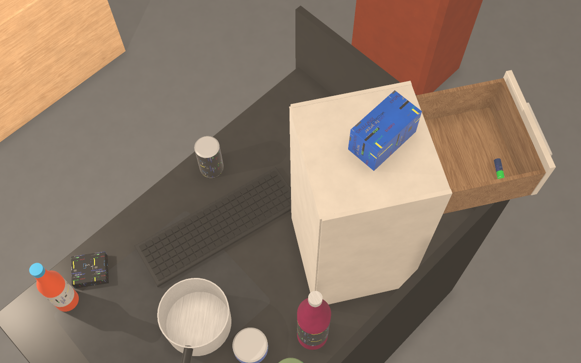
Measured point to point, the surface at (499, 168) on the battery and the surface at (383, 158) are 30 centimetres apart.
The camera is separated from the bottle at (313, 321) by 150 centimetres.
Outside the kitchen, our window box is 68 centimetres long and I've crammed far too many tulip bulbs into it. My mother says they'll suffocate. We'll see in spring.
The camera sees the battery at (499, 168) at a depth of 143 centimetres.
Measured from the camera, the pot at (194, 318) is 172 centimetres away.
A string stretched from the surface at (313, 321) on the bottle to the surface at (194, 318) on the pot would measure 36 centimetres.
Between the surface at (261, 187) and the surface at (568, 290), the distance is 121 centimetres.
